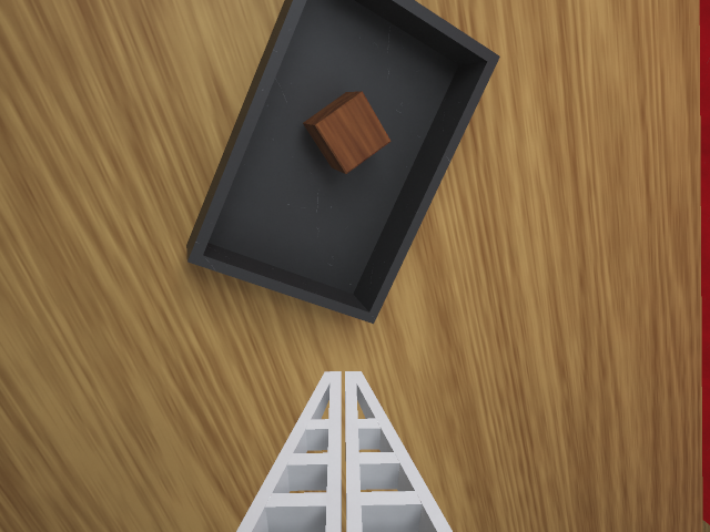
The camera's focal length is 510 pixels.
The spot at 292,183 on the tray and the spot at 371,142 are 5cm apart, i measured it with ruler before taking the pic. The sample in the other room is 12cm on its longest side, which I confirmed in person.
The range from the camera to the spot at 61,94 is 23cm.
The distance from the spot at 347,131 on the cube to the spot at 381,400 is 18cm.
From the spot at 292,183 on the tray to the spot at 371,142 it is 5cm.
